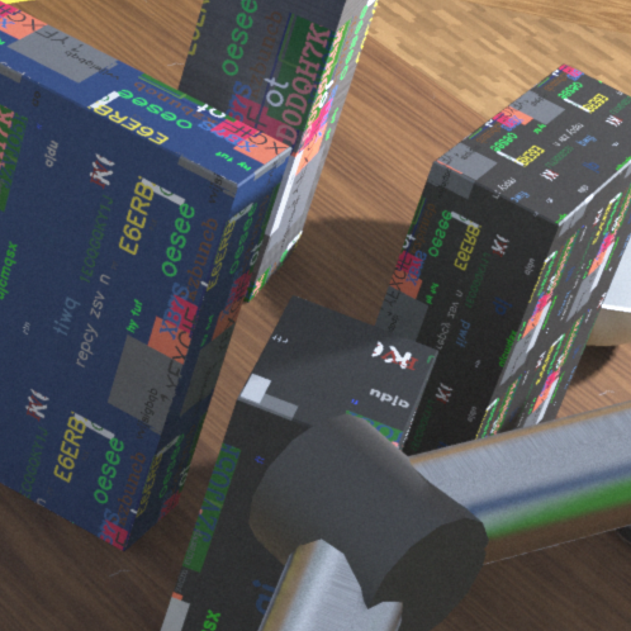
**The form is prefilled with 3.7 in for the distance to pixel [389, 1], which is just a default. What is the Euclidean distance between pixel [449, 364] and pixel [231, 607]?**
6.7 in

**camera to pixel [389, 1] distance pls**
156.1 in

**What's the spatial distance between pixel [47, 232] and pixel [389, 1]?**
113.4 in

